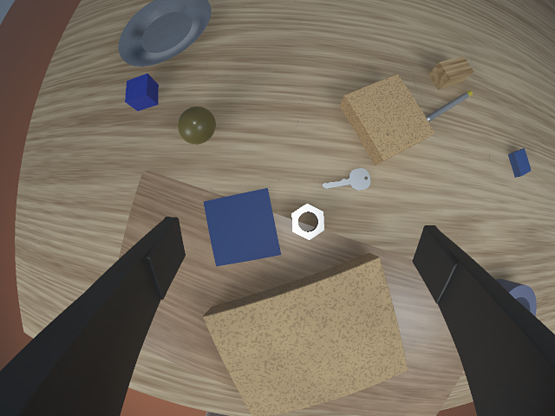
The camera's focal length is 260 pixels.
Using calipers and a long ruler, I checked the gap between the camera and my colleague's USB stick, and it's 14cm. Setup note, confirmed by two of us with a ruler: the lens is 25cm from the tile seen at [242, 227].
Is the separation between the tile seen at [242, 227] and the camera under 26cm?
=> yes
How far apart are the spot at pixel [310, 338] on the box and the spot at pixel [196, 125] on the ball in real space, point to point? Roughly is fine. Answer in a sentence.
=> The segment joining the spot at pixel [310, 338] on the box and the spot at pixel [196, 125] on the ball has a length of 22cm.
